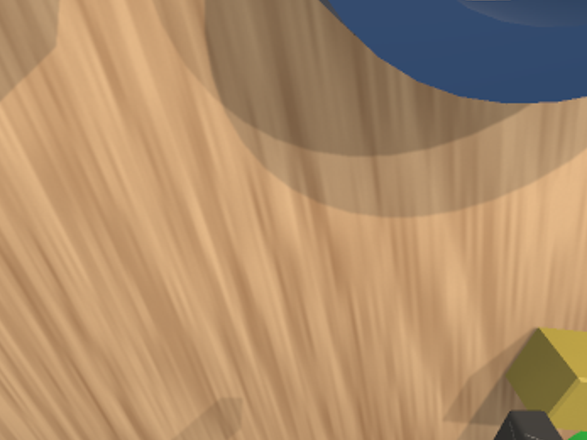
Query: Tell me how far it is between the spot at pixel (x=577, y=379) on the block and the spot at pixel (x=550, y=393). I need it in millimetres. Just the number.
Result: 10
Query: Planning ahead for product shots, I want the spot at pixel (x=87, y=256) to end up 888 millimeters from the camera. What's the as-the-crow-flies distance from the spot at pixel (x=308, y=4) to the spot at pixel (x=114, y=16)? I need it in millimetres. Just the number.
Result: 41
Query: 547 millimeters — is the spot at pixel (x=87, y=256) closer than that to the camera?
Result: yes
